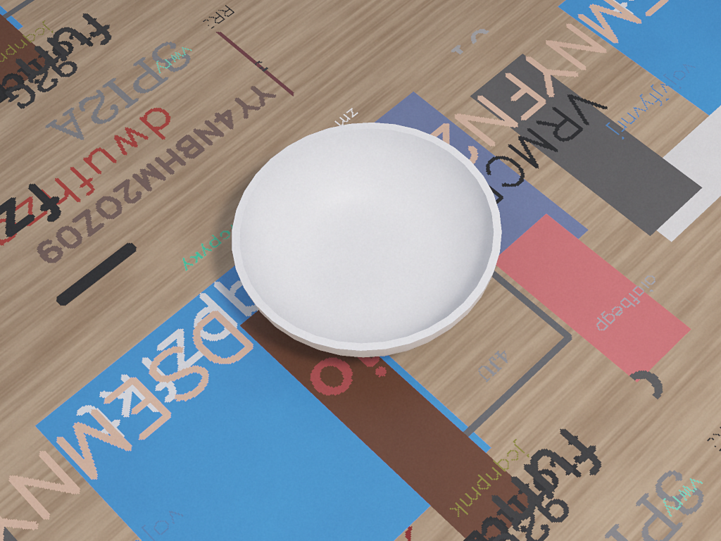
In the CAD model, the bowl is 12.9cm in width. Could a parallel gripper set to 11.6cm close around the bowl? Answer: No.
